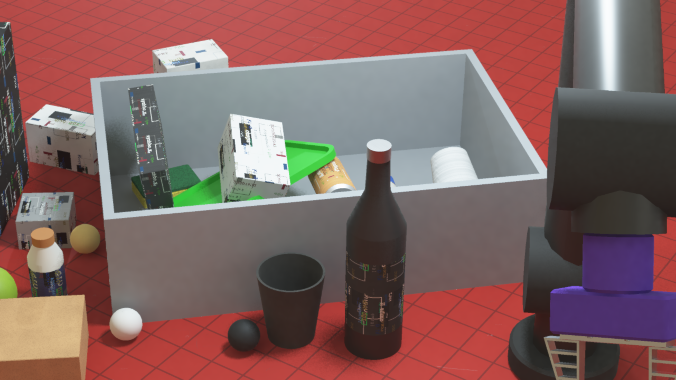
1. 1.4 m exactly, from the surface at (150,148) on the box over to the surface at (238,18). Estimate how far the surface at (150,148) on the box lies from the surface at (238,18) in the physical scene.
1.4 m.
